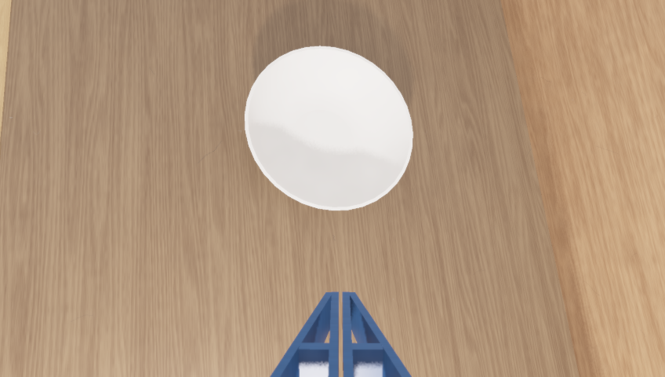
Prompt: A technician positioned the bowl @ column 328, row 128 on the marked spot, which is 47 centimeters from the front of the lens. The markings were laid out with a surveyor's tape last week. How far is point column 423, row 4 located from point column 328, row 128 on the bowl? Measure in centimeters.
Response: about 25.2 centimeters

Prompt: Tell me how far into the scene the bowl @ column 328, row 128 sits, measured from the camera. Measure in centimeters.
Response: 47 centimeters

